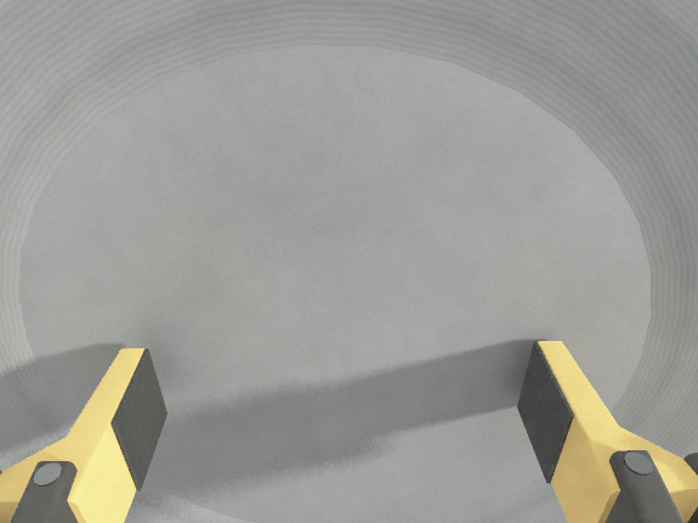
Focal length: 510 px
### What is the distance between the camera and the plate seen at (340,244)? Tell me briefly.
I'd estimate 11.1 centimeters.

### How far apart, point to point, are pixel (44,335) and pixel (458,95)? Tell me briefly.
Around 11.3 centimeters, point to point.

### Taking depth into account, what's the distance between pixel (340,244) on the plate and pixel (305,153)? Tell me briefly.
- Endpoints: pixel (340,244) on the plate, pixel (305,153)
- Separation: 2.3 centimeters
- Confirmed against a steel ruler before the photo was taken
Straight line: 2.3 centimeters.

